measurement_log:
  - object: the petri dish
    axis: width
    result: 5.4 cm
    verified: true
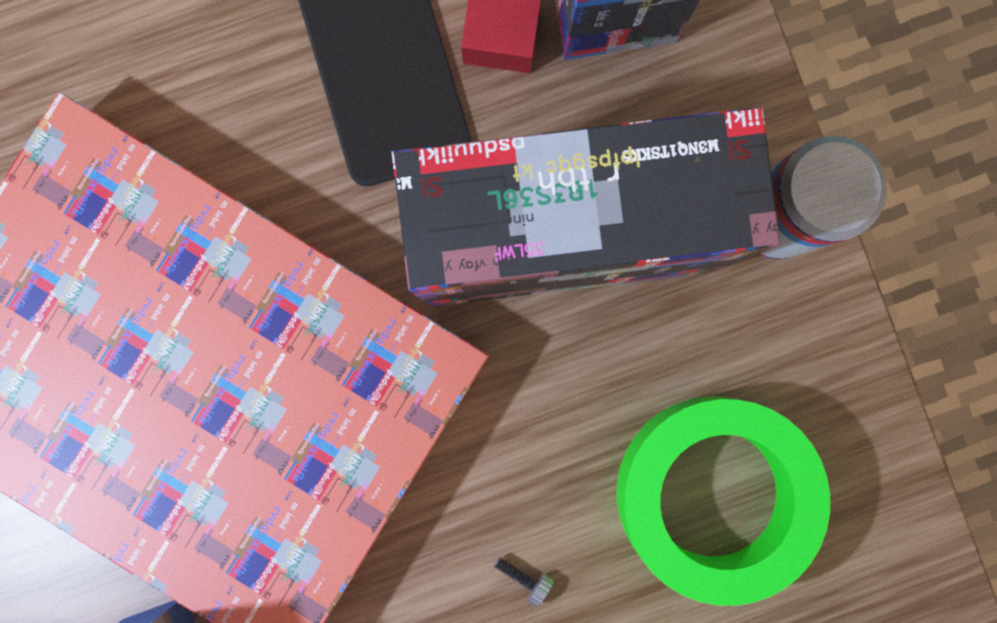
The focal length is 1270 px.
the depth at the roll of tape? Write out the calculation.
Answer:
Physical size ≈ 11.9 cm
Opposite edges: (618, 481), (827, 522)
Size in the image = √((827 - 618)² + (522 - 481)²) = 213 px
Distance from the camera = focal length · physical size / size in the image = 1270 · 11.9 / 213 = 71.0 cm
